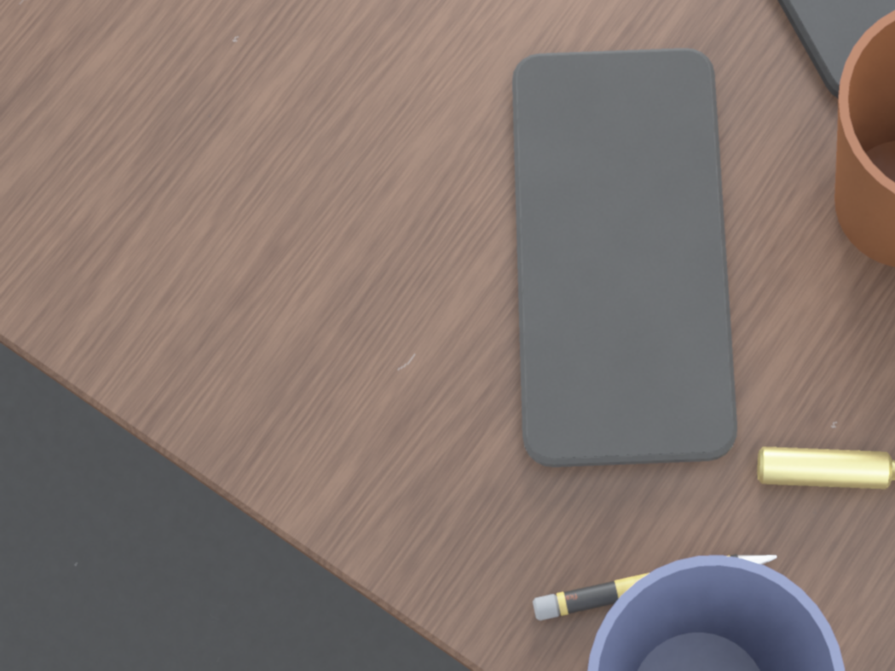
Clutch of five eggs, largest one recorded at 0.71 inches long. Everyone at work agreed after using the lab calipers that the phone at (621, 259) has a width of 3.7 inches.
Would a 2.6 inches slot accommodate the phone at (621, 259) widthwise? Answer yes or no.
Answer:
No
